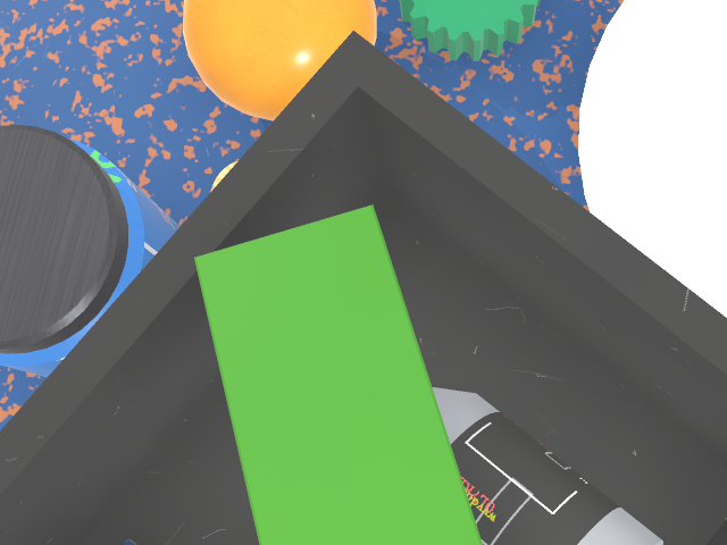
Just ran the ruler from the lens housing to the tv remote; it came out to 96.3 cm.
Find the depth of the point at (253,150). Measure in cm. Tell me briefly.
The point at (253,150) is at a depth of 31.3 centimeters.
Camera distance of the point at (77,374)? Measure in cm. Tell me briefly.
The distance from the camera to the point at (77,374) is 30.4 centimeters.
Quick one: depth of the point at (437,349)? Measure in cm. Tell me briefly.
The depth of the point at (437,349) is 41.5 centimeters.
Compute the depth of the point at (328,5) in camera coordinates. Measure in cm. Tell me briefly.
The point at (328,5) has a depth from the camera of 38.2 centimeters.
